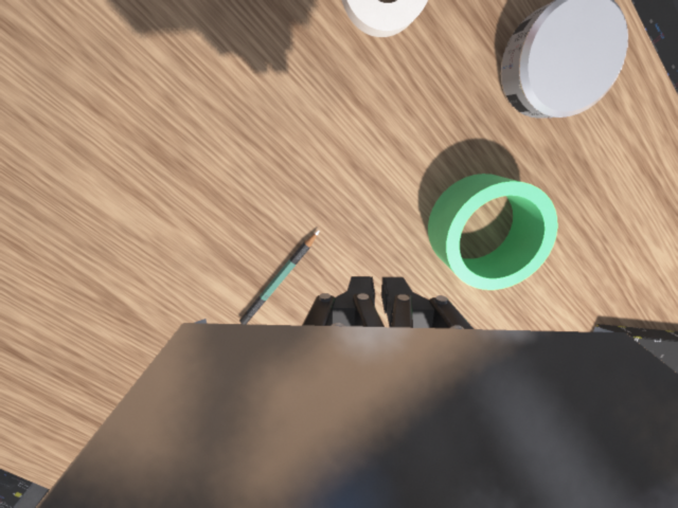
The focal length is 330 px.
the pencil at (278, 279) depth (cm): 32.3
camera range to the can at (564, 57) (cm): 24.7
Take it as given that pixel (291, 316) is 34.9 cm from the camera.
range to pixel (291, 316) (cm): 34.9
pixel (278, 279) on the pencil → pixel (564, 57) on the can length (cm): 29.8
